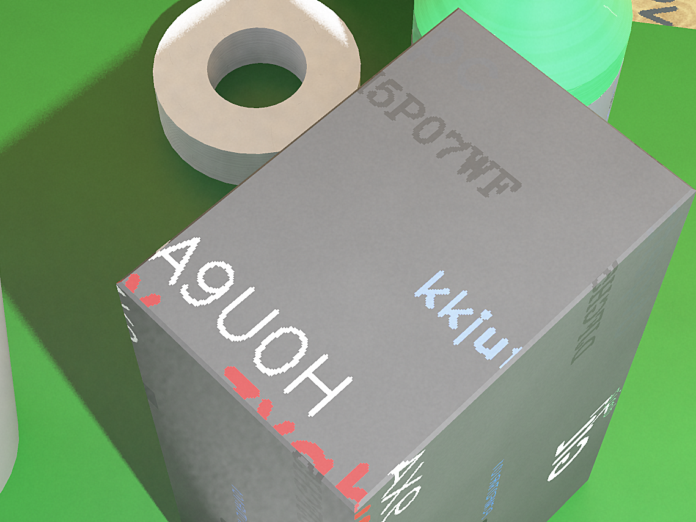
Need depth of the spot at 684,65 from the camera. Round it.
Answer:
Somewhere near 51 centimetres.
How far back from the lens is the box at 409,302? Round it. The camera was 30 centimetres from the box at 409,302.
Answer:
The depth is 30 centimetres.
